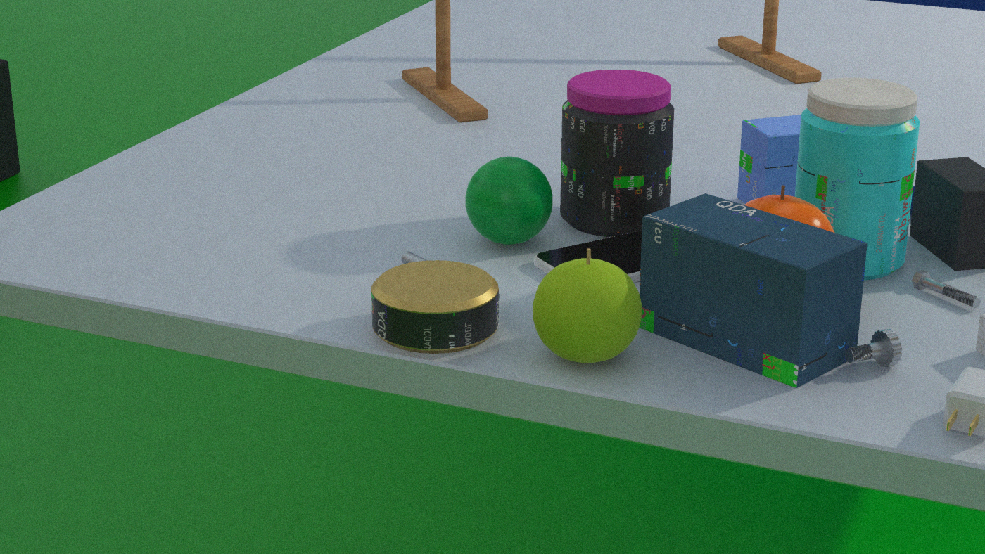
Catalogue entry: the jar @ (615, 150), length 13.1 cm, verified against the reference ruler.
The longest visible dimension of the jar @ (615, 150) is 13.1 cm.
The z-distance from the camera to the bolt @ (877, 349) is 105.8 cm.
